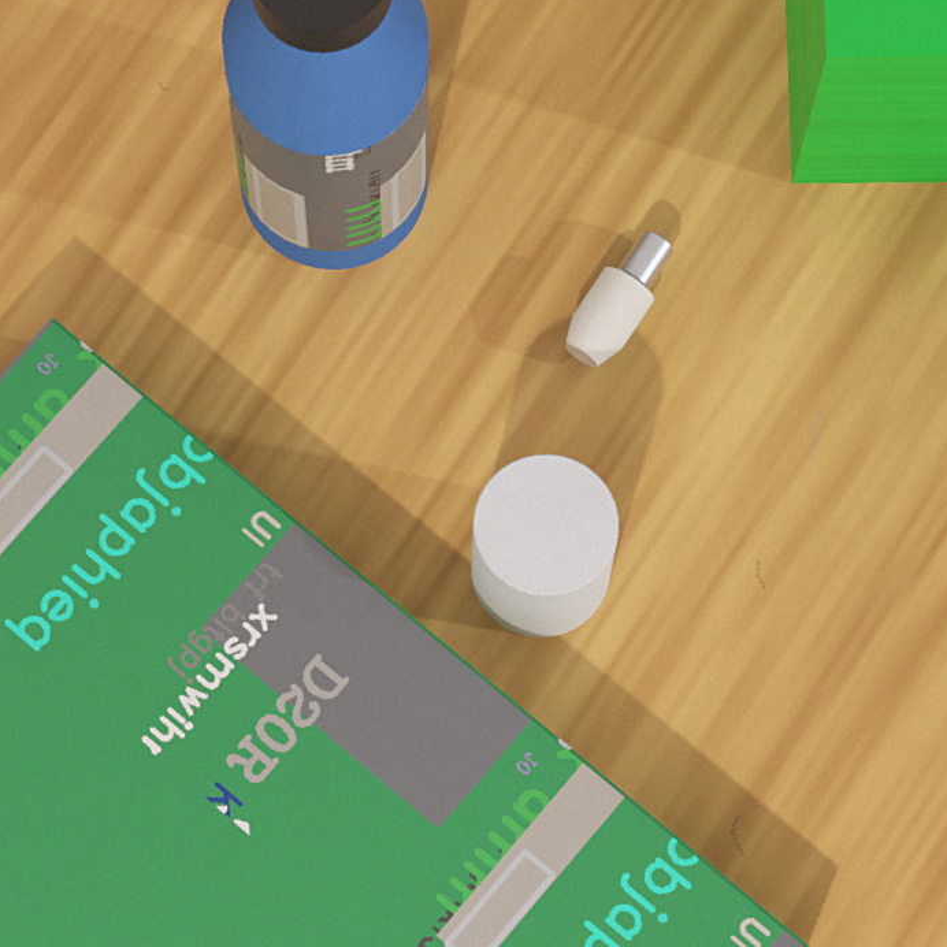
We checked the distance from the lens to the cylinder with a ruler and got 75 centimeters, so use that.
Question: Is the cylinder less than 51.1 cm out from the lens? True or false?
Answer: False.

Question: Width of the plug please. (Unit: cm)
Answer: ~1.1 cm.

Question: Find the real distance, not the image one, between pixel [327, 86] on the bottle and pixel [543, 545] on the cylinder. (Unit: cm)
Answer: ~9.5 cm.

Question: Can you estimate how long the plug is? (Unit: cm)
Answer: ~2.9 cm.

